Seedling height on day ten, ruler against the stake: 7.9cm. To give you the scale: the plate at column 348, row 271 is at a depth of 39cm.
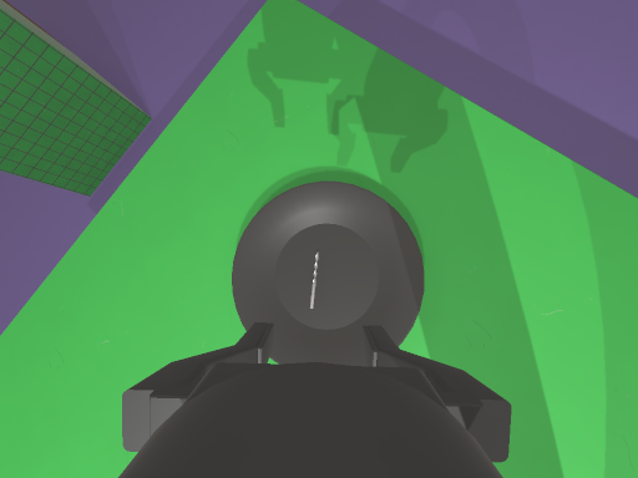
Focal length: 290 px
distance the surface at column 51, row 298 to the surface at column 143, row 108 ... 175.5cm
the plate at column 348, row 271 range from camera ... 39cm
